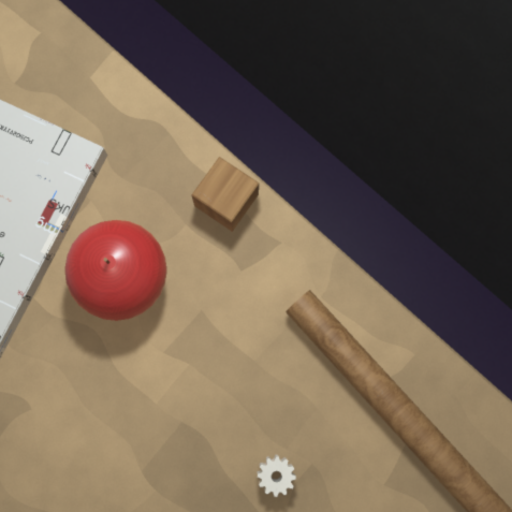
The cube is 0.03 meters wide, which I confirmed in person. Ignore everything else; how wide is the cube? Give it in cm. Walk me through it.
Physical size ≈ 3.0 cm (from the question)
There's nothing to calculate: the width is 3.0 cm.
